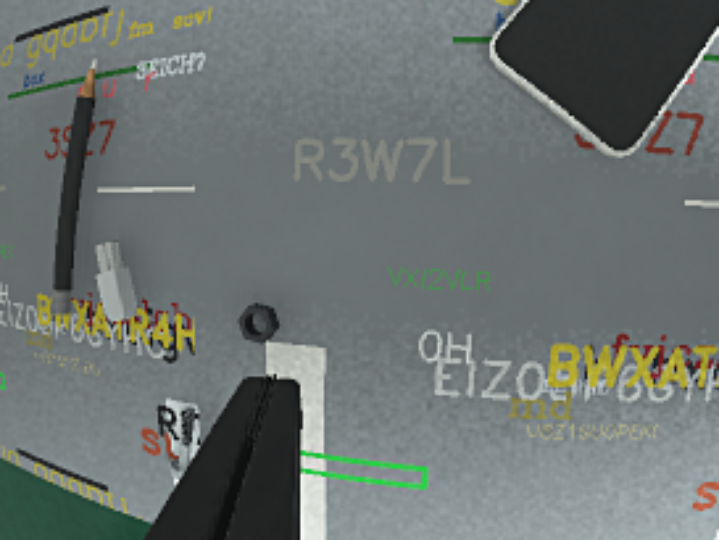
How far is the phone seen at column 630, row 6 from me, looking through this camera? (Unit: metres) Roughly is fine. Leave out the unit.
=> 0.17
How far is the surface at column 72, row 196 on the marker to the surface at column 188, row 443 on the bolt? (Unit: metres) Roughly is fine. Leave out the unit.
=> 0.15
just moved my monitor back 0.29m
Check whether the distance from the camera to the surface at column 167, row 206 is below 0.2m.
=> No.
